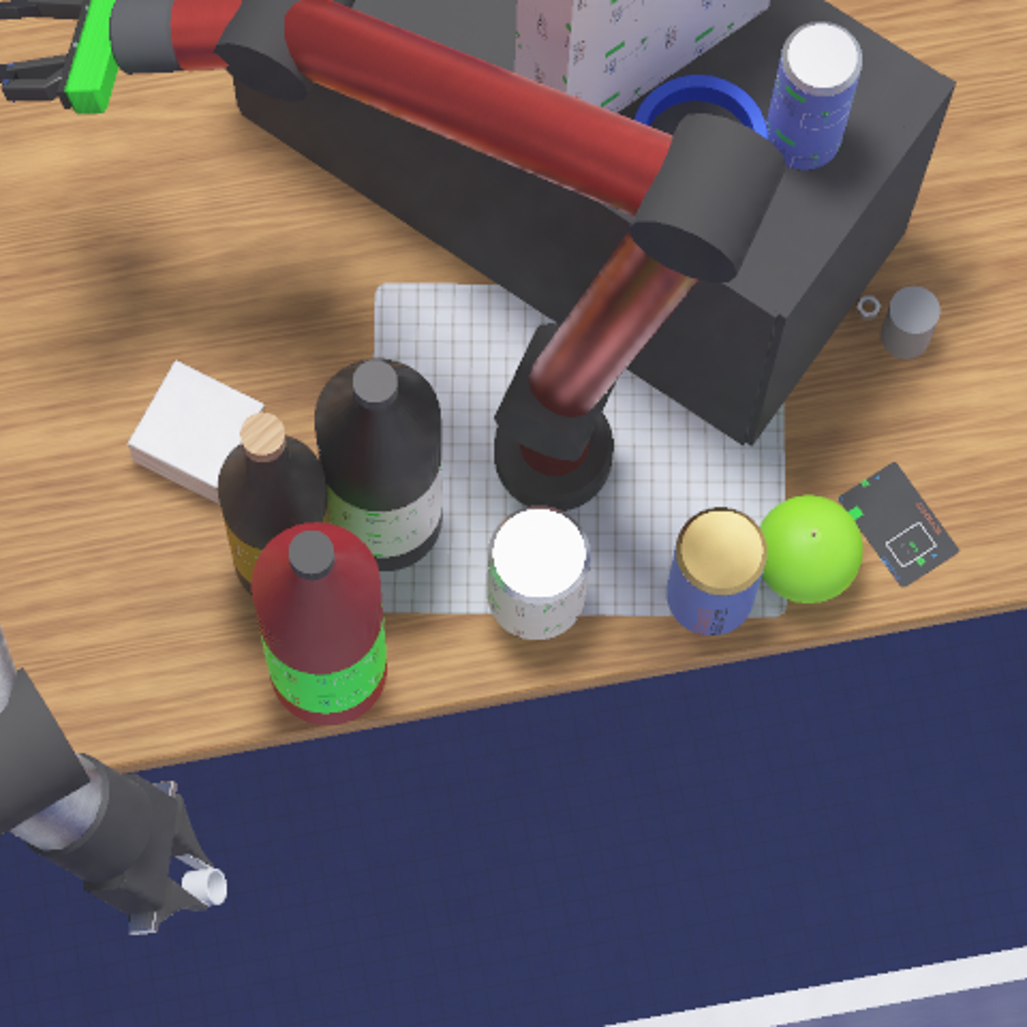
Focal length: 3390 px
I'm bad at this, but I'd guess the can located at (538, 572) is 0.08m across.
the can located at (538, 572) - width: 0.07m
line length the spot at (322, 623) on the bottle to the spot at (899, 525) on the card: 0.51m
